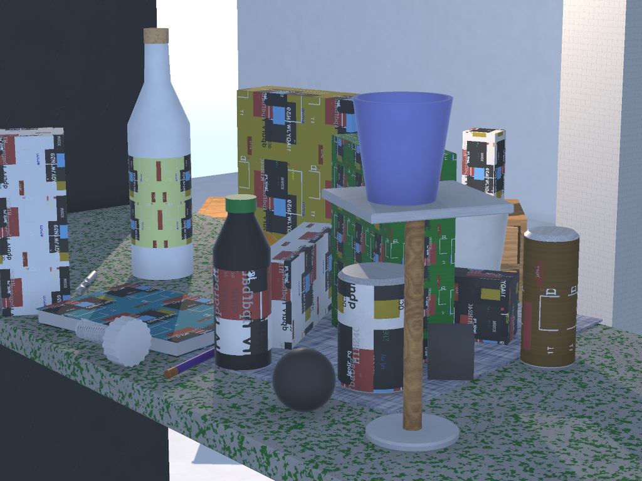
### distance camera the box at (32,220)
Roughly 1.55 m.

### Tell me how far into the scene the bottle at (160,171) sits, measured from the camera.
Roughly 1.7 m.

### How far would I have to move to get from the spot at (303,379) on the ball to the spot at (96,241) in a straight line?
Roughly 0.77 m.

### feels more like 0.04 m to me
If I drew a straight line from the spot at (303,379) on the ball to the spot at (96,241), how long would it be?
Roughly 0.77 m.

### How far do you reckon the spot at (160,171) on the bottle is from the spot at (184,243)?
Roughly 0.1 m.

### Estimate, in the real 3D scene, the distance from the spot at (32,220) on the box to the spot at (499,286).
Roughly 0.51 m.

